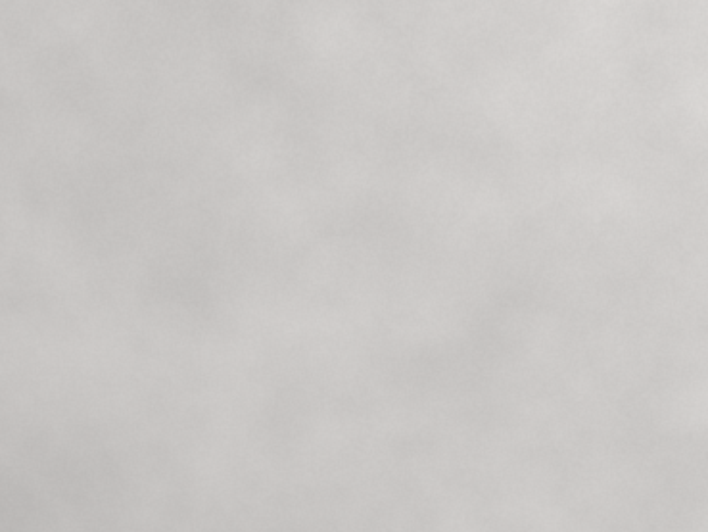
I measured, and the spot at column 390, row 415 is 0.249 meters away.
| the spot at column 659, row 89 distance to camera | 0.22 meters |
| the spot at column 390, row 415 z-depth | 0.249 meters |
